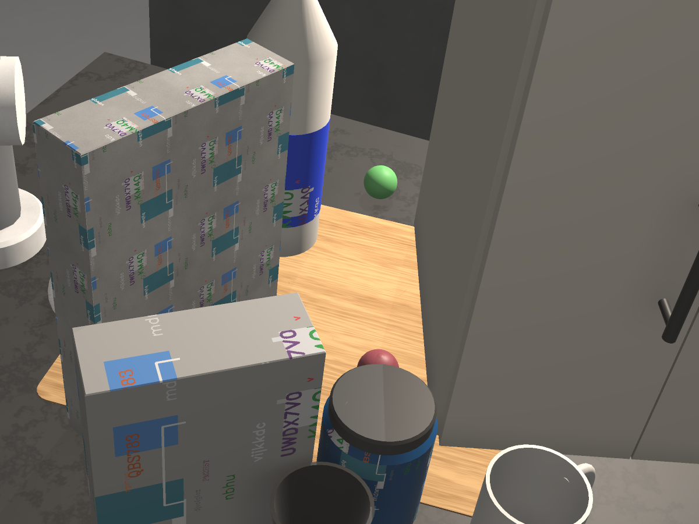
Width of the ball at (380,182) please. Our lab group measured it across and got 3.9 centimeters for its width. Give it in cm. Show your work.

Real size ≈ 3.9 cm (from the question)
There's nothing to calculate: the width is 3.9 cm.
